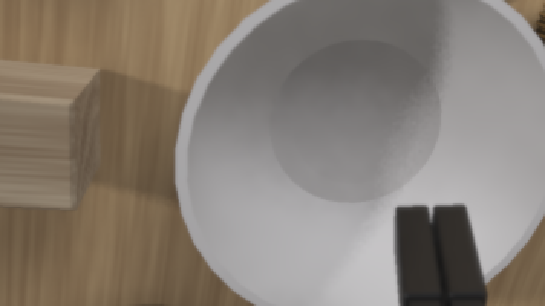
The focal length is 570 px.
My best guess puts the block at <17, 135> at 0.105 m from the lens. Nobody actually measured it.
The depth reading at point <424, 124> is 0.192 m.
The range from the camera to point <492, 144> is 0.182 m.
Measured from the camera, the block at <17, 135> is 0.156 m away.
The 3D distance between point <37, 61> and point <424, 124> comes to 0.124 m.
